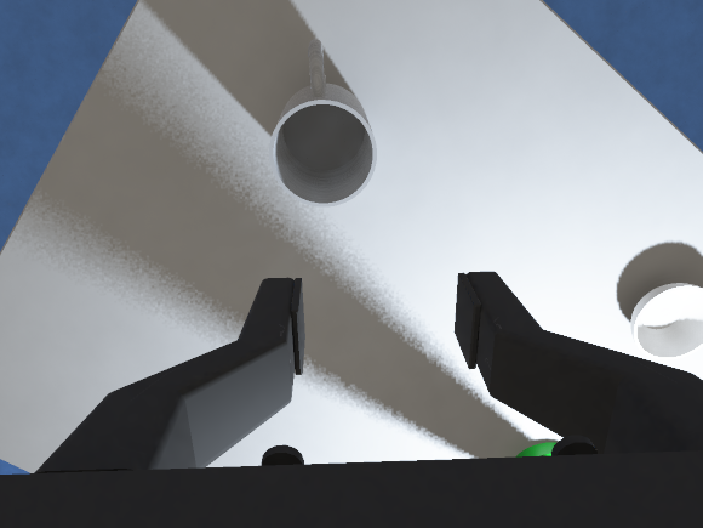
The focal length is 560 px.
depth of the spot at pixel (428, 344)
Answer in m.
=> 0.584
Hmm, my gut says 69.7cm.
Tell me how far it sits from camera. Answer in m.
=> 0.584
